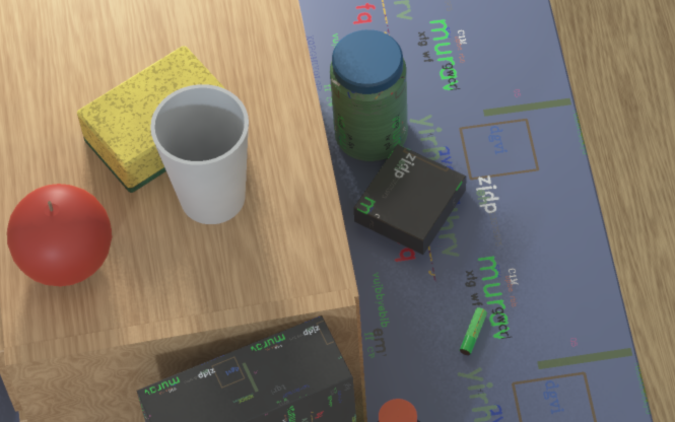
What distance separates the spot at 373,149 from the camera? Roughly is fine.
1.8m

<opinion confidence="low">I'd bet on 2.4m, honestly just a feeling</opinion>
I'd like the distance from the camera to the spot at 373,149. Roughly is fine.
1.8m

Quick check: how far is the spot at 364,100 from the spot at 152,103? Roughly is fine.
0.3m

